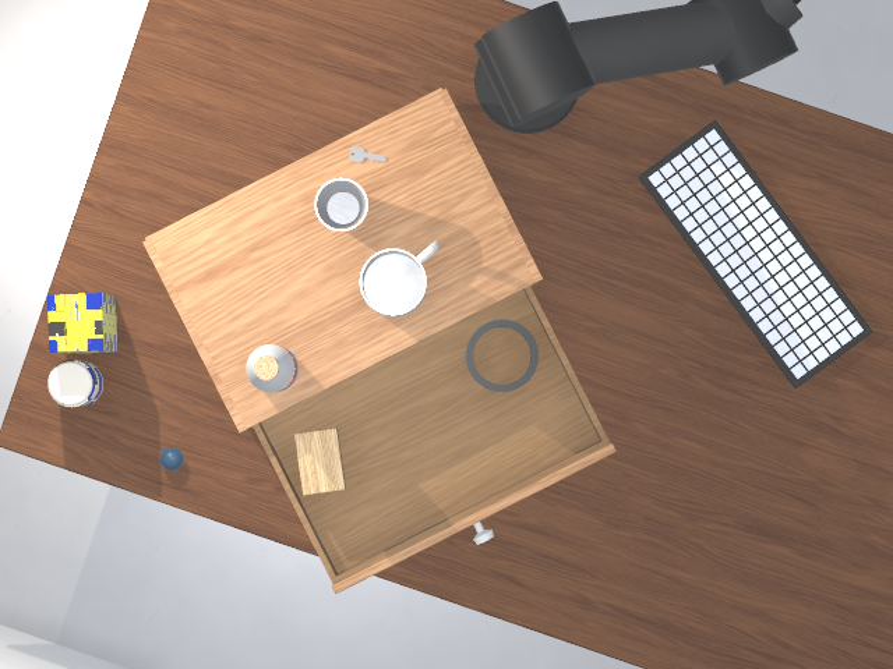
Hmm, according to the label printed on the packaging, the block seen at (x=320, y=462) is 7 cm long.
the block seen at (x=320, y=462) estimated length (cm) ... 7
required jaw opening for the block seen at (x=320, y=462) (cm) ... 5
